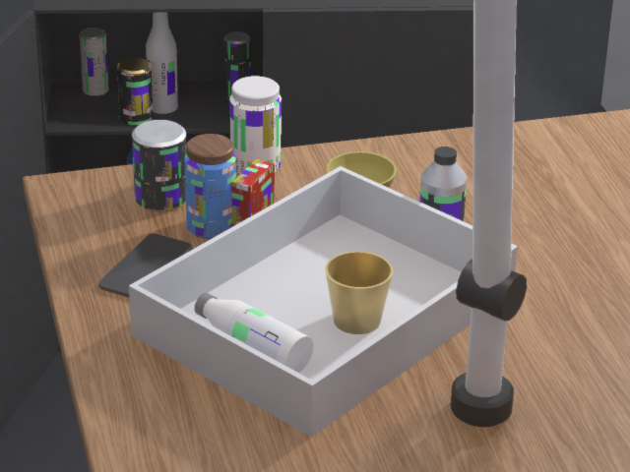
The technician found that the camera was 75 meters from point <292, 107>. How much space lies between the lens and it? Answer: It looks closer to 3.47 meters, so I'd double-check that 75 meters.
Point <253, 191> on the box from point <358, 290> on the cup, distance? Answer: About 0.28 meters.
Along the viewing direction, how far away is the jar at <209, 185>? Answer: About 2.36 meters.
